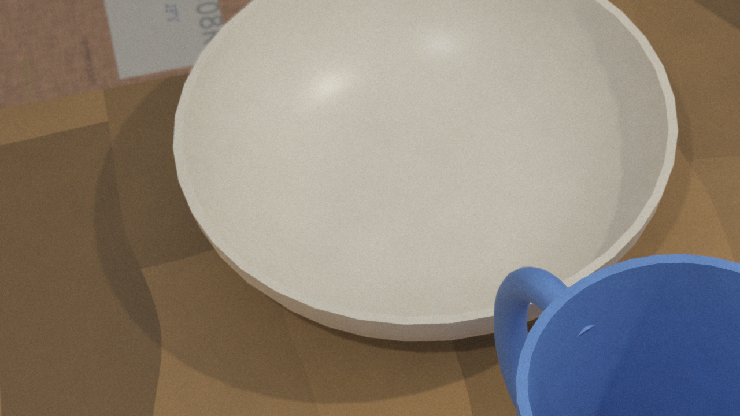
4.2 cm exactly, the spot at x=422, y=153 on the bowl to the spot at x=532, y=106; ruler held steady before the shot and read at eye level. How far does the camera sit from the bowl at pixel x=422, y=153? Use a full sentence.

Seen from the camera, the bowl at pixel x=422, y=153 lies at a depth of 86.4 cm.

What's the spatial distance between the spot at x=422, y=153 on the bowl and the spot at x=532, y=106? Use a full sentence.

A string stretched from the spot at x=422, y=153 on the bowl to the spot at x=532, y=106 would measure 4.2 cm.

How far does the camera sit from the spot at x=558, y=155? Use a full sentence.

The camera sees the spot at x=558, y=155 at a depth of 85.8 cm.

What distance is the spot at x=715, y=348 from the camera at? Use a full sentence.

Relative to the camera, the spot at x=715, y=348 sits at a depth of 71.3 cm.

